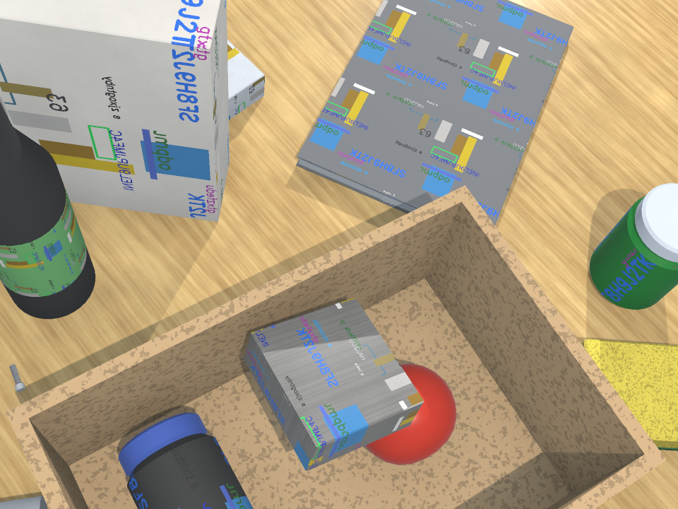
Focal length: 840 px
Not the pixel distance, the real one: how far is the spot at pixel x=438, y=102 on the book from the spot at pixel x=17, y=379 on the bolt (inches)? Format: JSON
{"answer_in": 15.2}
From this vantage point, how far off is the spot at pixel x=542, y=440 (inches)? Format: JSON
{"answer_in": 22.6}
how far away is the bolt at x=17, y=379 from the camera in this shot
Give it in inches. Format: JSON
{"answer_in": 22.2}
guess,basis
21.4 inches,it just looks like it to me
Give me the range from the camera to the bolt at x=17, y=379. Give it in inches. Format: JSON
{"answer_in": 22.2}
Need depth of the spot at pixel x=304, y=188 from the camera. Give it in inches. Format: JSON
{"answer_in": 25.9}
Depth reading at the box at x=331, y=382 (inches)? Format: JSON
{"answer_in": 19.1}
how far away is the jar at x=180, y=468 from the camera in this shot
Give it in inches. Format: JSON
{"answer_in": 19.4}
